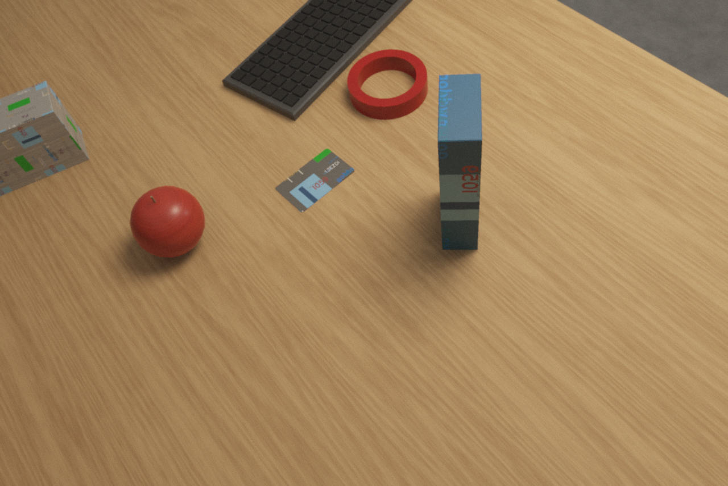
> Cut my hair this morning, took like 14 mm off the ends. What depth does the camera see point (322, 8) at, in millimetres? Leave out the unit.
939
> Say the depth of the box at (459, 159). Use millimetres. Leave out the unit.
585
